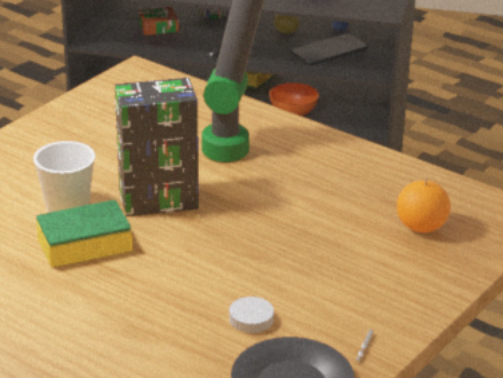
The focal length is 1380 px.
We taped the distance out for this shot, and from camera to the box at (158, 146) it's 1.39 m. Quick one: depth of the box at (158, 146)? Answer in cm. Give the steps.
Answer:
Depth = 139.0 cm (your figure)
No estimate is needed, so the answer is 139.0 cm.
